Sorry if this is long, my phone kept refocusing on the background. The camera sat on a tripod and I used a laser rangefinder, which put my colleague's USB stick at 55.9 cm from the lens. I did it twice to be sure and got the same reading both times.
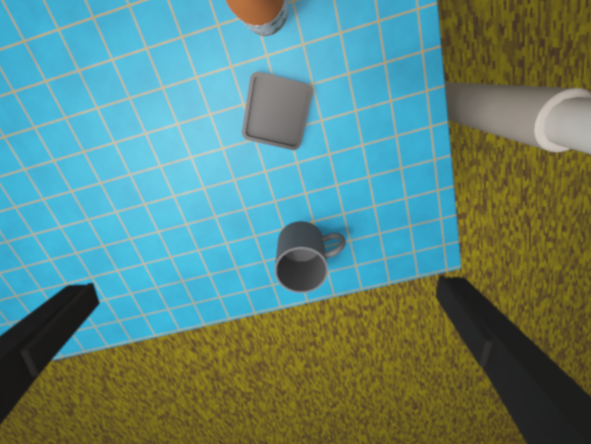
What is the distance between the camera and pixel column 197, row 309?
63.7 cm
